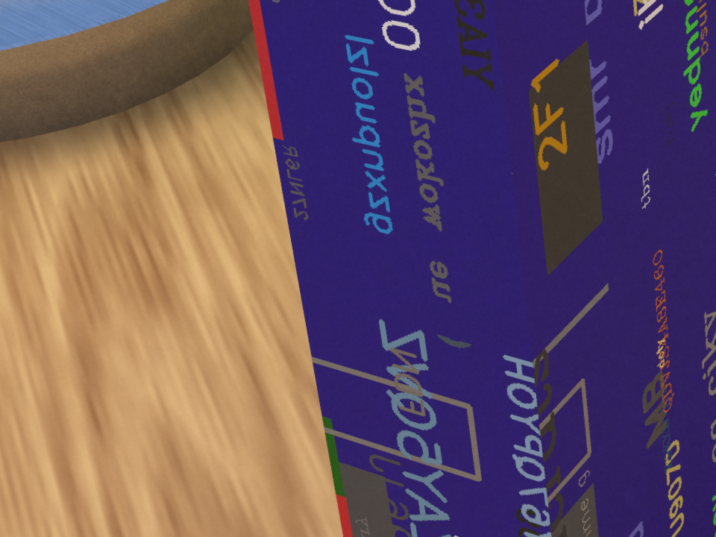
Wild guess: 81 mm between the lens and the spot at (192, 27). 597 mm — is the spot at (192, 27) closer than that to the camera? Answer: no
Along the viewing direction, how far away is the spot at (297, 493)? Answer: 552 mm, roughly.
